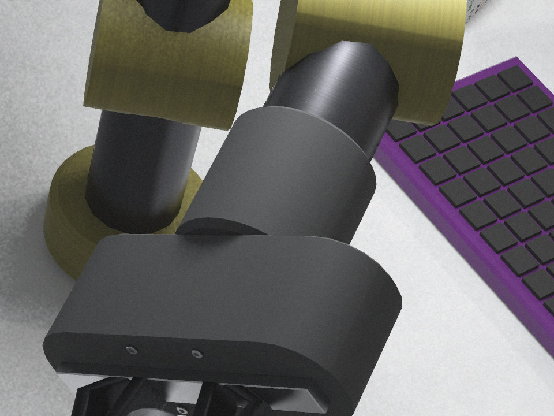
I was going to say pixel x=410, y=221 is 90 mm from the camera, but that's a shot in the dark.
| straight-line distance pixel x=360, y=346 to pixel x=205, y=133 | 441 mm. |
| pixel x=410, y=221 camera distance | 1231 mm. |
